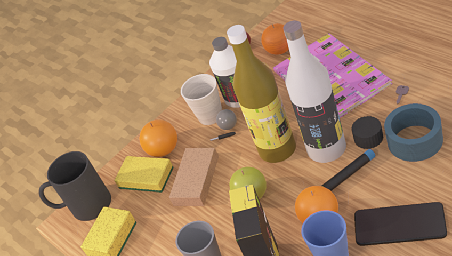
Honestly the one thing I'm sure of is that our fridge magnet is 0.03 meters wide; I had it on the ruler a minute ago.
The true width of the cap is 0.05 meters.
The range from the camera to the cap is 1.33 meters.
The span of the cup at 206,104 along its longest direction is 0.1 meters.
